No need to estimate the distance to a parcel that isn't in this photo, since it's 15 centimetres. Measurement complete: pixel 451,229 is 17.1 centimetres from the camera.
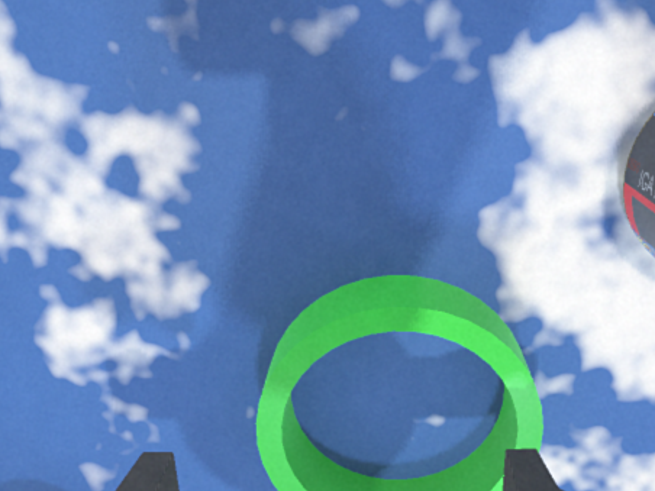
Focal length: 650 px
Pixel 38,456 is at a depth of 20.7 centimetres.
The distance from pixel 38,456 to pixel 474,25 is 17.8 centimetres.
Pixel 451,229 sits 17.1 centimetres from the camera.
